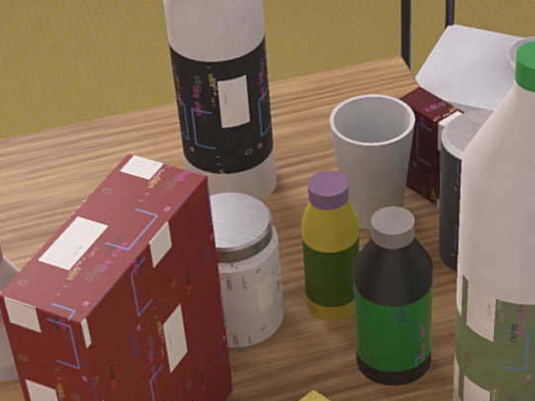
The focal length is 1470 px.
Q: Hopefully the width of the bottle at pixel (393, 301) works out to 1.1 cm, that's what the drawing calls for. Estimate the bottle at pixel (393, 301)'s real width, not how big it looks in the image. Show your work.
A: Depth ~ 104.3 cm
Endpoints: (354, 295), (431, 295)
Size in pixels = 431 - 354 = 77 px
True size = depth * size in pixels / focal length = 104.3 * 77 / 1470 = 5.5 cm
